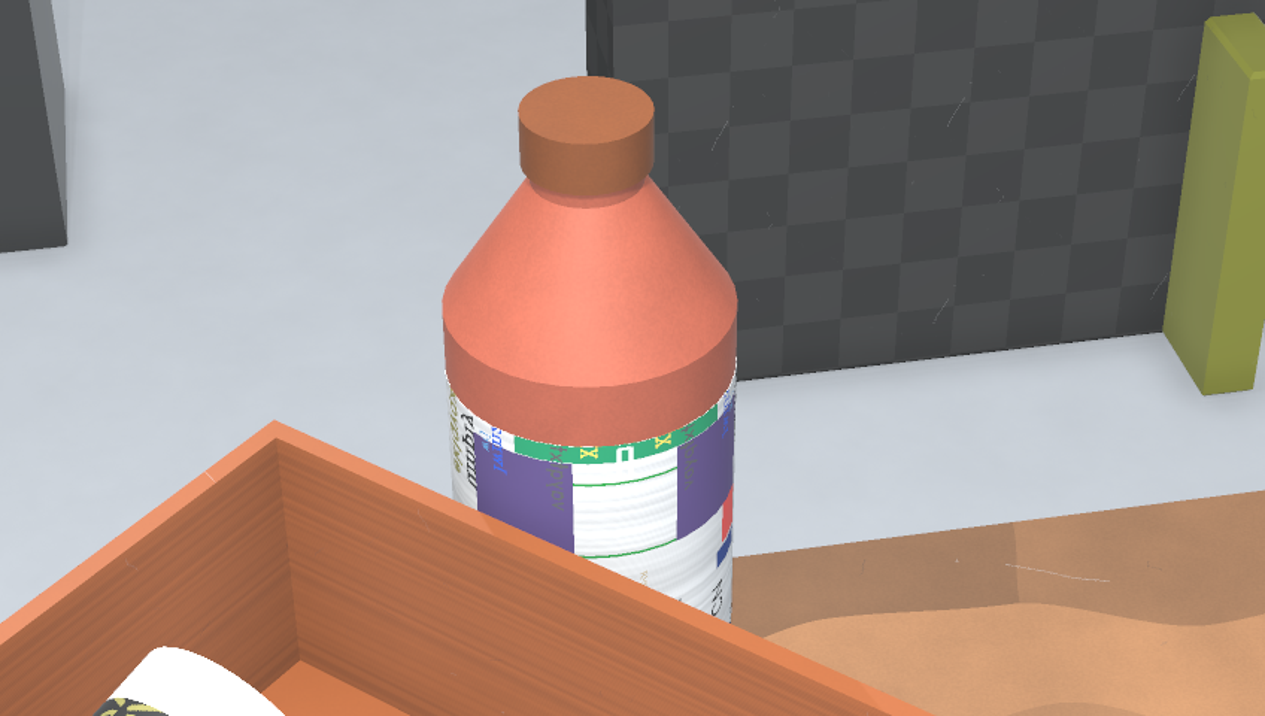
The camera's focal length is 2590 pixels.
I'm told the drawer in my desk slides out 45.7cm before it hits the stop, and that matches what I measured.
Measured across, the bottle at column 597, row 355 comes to 6.6cm.
